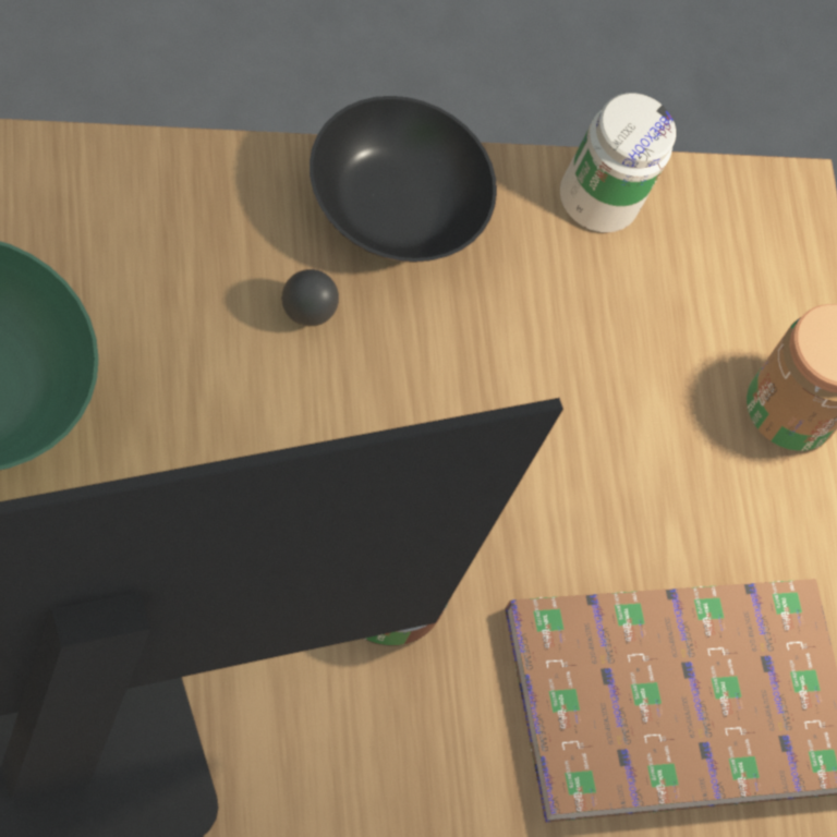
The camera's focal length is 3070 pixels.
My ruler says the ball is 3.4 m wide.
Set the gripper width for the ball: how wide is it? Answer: About 0.04 m, going by the photo. Is 3.4 m a typo?
